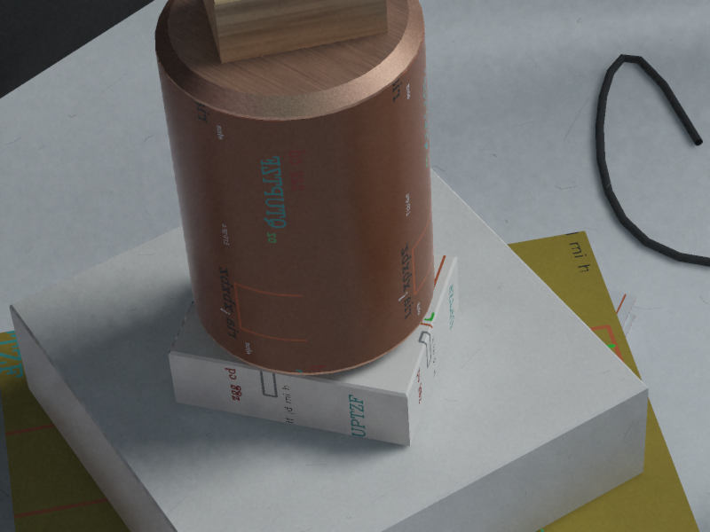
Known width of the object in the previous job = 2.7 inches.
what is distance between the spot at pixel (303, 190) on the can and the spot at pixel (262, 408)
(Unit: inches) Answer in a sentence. The 3D distance between the spot at pixel (303, 190) on the can and the spot at pixel (262, 408) comes to 3.9 inches.
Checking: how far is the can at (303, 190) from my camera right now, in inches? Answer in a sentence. Measured from the camera, the can at (303, 190) is 23.5 inches away.
